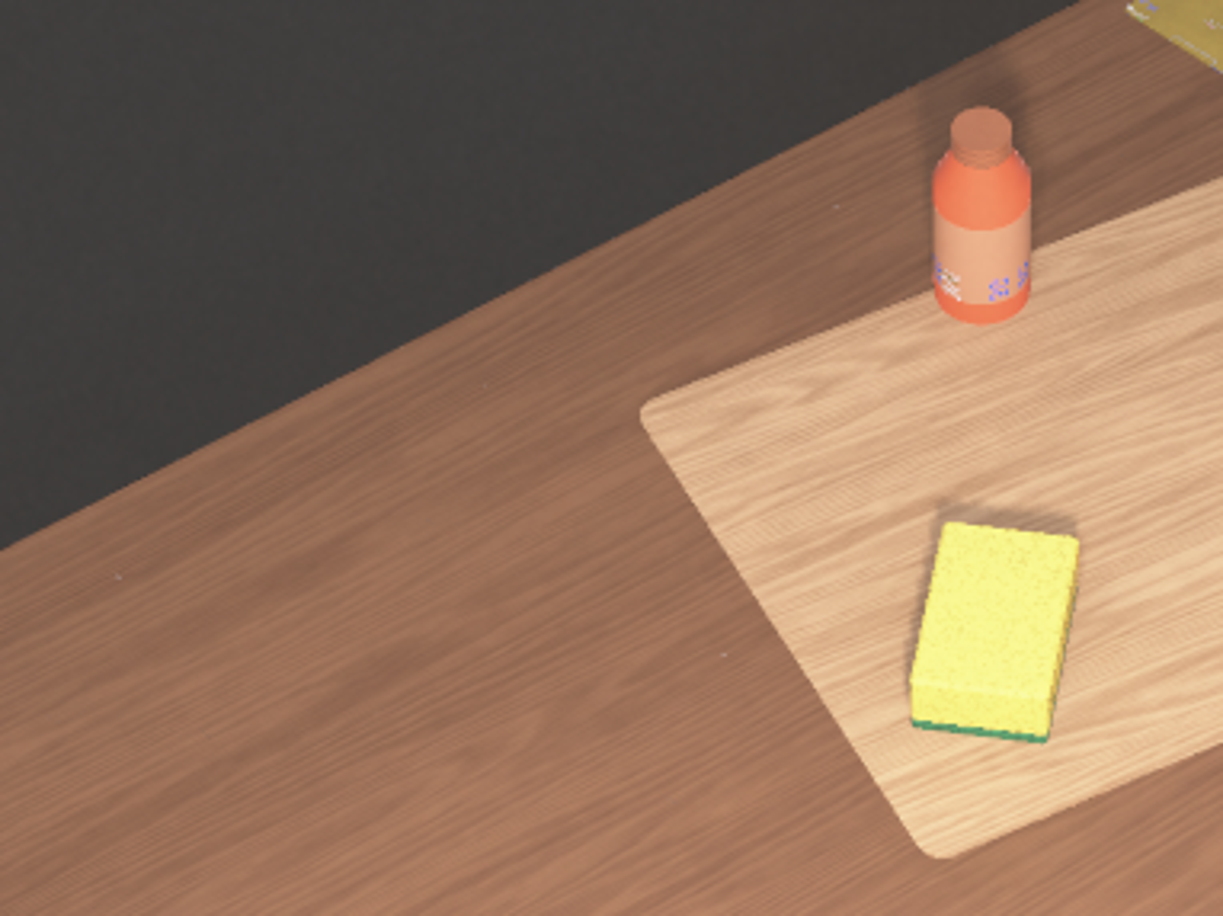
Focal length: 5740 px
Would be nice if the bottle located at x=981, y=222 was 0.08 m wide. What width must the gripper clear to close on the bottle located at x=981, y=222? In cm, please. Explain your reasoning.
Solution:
Distance from the camera ≈ 285.0 cm
Edges: (933, 216), (1029, 216)
Apparent span = 1029 - 933 = 96 px
Real span = distance from the camera × apparent span / focal length = 285.0 × 96 / 5740 = 4.8 cm
